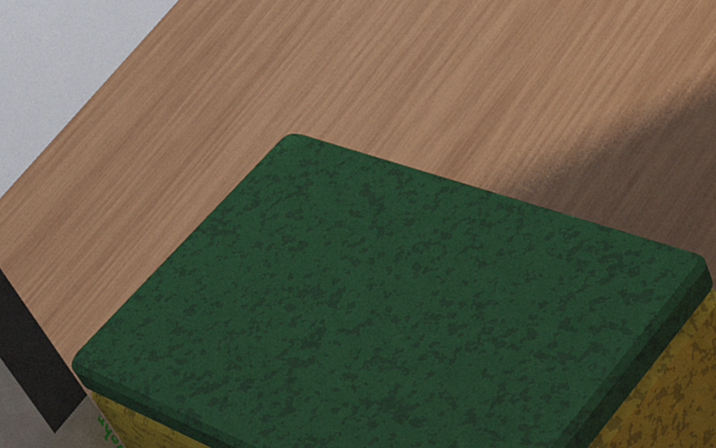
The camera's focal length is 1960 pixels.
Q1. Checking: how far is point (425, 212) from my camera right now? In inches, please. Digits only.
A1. 11.9

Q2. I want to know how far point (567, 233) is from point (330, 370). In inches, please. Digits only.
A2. 1.6

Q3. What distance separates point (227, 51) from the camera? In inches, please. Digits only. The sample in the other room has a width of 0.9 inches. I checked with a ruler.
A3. 16.4

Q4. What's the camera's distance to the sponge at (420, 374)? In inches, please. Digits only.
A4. 10.9

